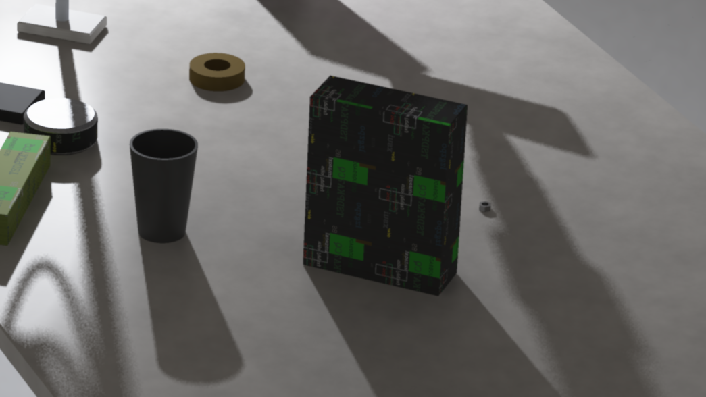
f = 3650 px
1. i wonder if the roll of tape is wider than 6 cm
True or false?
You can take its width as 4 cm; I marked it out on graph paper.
False
